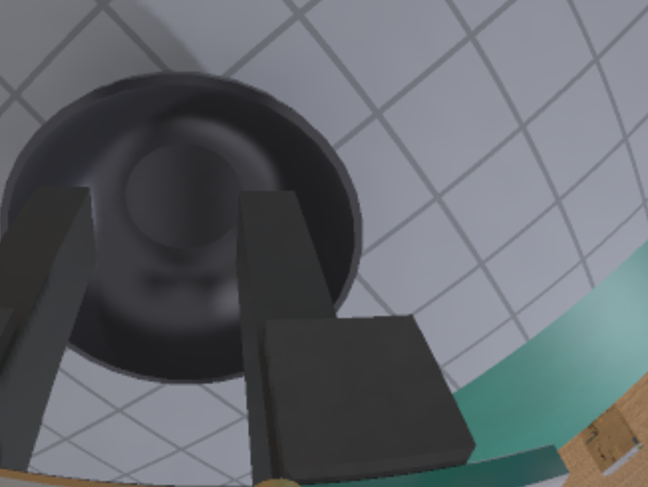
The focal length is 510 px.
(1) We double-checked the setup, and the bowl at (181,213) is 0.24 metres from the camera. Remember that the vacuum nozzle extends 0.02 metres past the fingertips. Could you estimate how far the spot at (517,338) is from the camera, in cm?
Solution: approximately 35.1 centimetres
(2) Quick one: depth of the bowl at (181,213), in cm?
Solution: 24 centimetres
